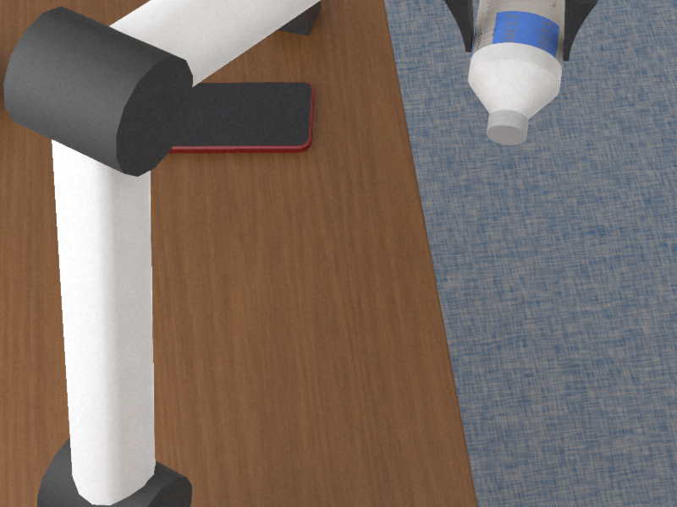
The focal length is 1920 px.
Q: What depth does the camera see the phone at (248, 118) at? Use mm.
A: The depth of the phone at (248, 118) is 1555 millimeters.
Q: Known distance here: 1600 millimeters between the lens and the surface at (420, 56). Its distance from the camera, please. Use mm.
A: Along the camera's viewing axis, the surface at (420, 56) is 1600 millimeters out.
